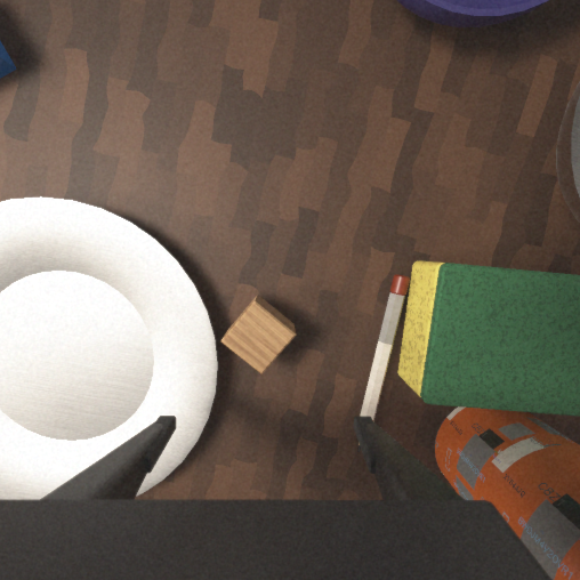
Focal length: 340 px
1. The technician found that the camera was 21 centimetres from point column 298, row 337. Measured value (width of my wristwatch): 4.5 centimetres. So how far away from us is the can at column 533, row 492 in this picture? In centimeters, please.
Approximately 14.4 centimetres
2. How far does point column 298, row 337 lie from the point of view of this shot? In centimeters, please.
21 centimetres
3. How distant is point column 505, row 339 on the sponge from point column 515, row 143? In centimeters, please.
Approximately 11.6 centimetres
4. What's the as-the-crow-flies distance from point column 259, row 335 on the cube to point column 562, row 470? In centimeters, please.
Approximately 14.6 centimetres
